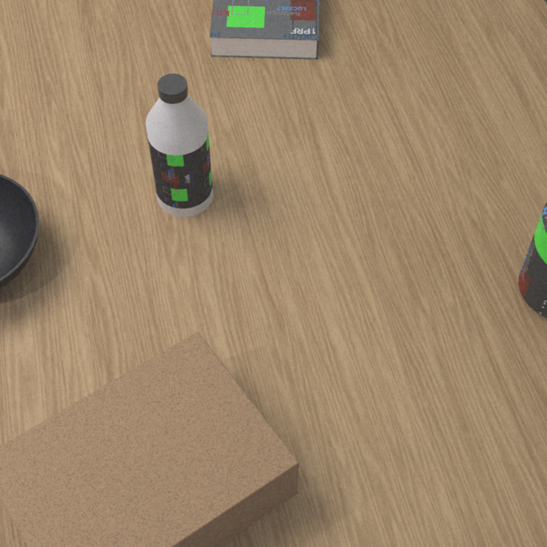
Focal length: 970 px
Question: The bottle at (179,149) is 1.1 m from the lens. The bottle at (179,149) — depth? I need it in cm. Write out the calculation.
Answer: Distance = 110.0 cm (your figure)
No estimate is needed, so the answer is 110.0 cm.
